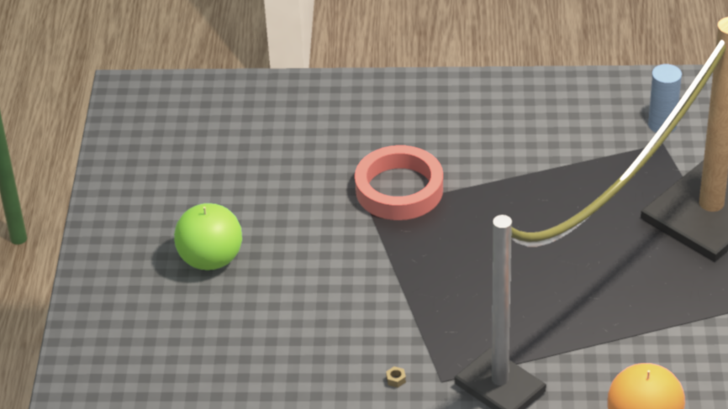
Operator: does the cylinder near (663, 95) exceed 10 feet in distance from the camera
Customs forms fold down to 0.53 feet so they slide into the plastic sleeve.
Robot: no
